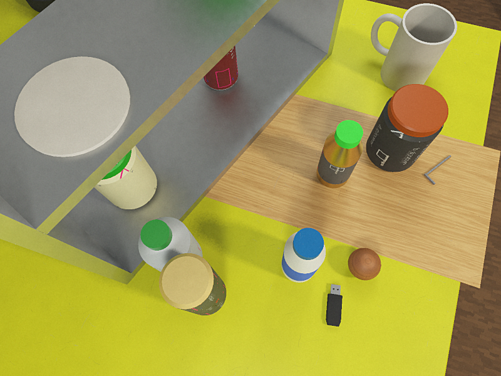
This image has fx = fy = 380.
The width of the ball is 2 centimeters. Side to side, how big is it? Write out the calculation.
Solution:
Actual size = 2.0 cm (as stated)
So the width is 2.0 cm.
